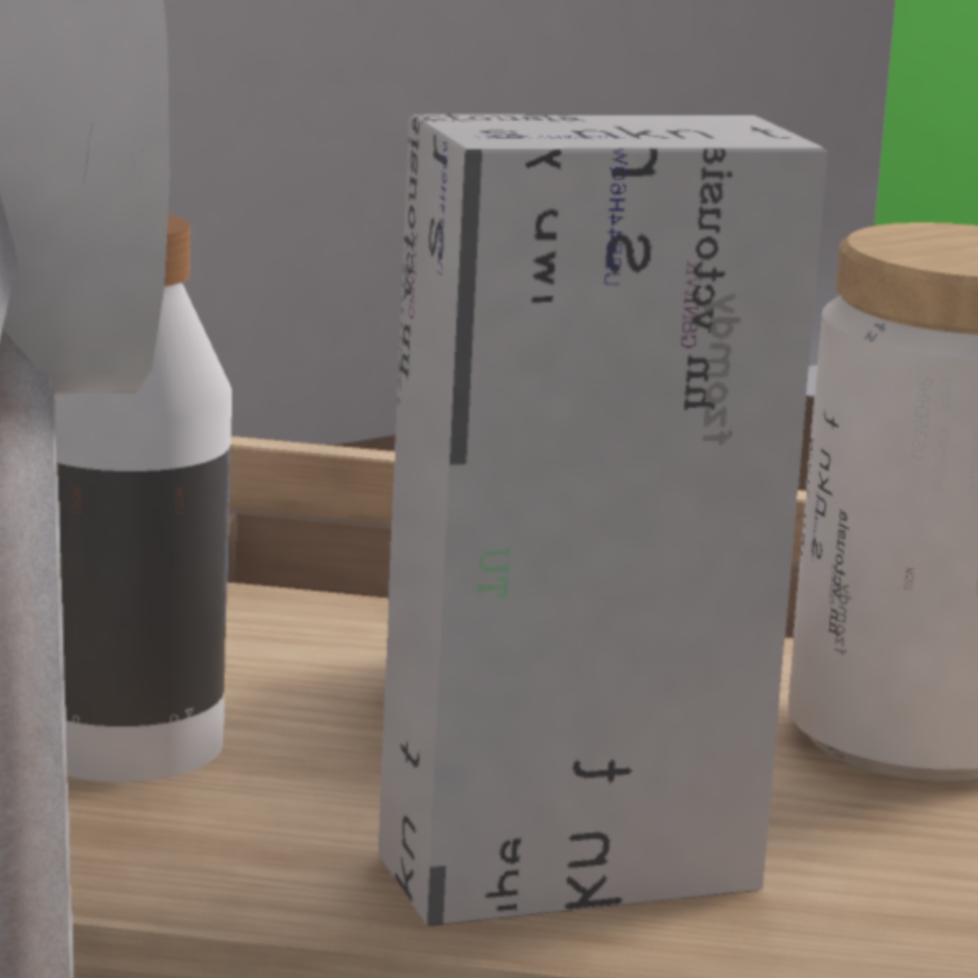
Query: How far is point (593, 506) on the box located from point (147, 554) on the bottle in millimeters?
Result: 131 millimeters
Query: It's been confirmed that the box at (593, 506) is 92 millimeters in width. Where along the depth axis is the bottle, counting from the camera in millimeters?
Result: 705 millimeters
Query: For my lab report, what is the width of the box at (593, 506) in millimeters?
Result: 92 millimeters
